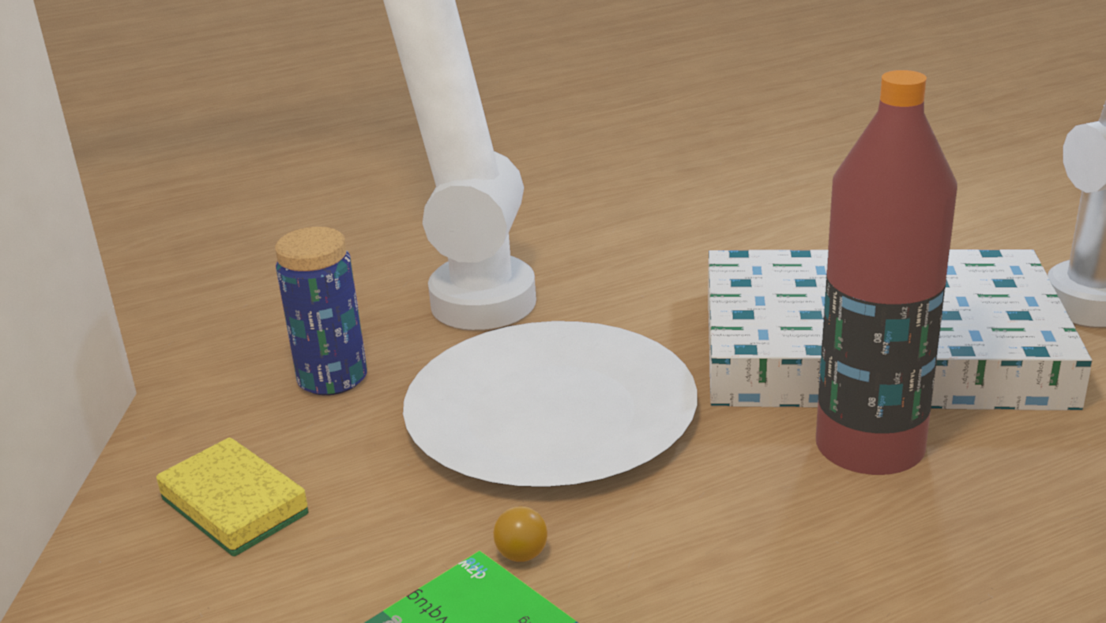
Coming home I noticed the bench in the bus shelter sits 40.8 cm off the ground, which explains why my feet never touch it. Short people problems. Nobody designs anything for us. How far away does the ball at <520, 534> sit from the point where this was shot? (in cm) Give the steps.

Real size ≈ 3.9 cm
Edges: (493, 534), (547, 534)
Size in the image = 547 − 493 = 54 px
Focal length ≈ 1230 px
Distance = focal length × real size / size in the image = 1230 × 3.9 / 54 = 88.8 cm
